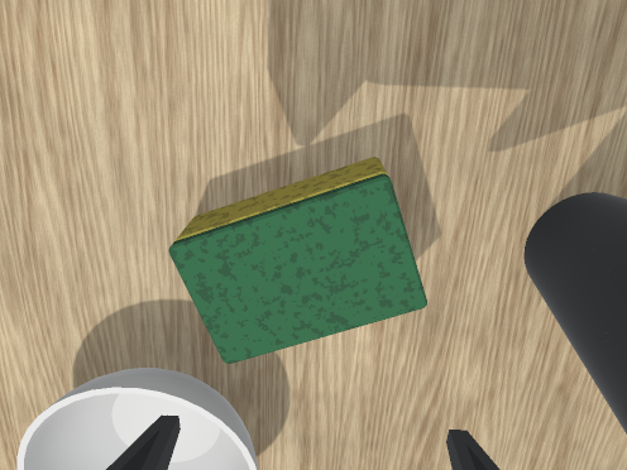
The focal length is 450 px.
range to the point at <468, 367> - 23.2 centimetres
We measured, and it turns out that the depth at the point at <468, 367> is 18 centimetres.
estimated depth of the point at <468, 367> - 18 centimetres
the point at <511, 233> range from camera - 15.8 centimetres
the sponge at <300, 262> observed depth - 13.3 centimetres
